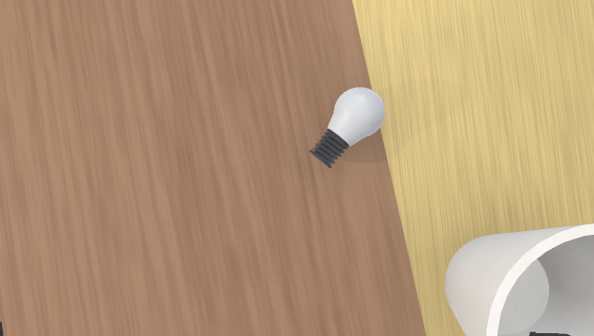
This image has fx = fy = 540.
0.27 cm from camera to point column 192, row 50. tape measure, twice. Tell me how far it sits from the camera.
It looks closer to 27.6 cm, so I'd double-check that 0.27 cm.

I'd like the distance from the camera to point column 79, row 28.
28 cm.

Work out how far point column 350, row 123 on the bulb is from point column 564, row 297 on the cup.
11.9 cm.

